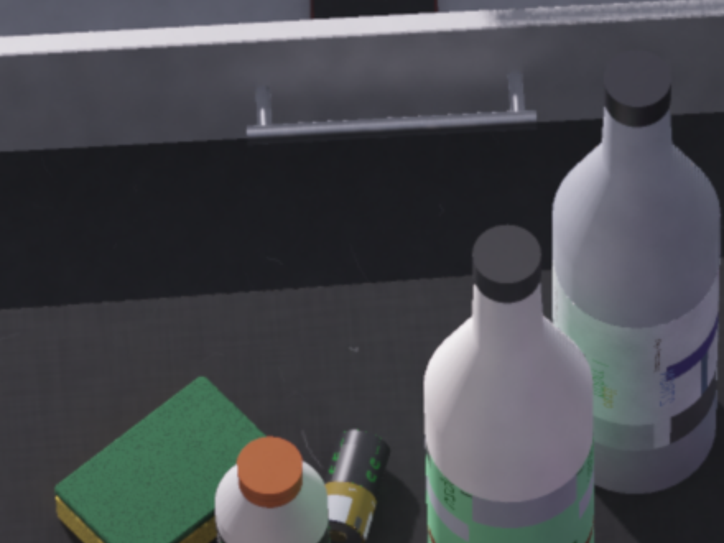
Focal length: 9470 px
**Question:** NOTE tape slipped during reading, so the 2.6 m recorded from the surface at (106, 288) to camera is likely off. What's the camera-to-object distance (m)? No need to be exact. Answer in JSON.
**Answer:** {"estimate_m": 5.4}

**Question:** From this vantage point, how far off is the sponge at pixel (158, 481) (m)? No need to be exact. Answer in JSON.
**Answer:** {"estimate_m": 4.4}

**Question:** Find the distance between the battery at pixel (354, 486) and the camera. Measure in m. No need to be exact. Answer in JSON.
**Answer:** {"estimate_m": 4.4}

